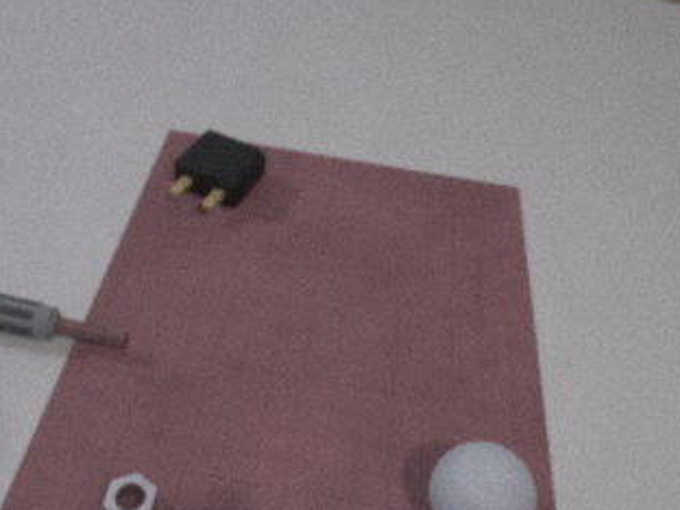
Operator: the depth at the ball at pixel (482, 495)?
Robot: 26.7 centimetres from the camera.
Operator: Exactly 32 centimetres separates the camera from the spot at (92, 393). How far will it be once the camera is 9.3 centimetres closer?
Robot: It works out to 22.7 centimetres.
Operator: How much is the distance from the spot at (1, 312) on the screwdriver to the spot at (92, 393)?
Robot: Straight line: 6 centimetres.
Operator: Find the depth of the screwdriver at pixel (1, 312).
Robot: The depth is 32.5 centimetres.
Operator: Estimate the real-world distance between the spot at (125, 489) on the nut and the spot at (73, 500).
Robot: Straight line: 2.3 centimetres.
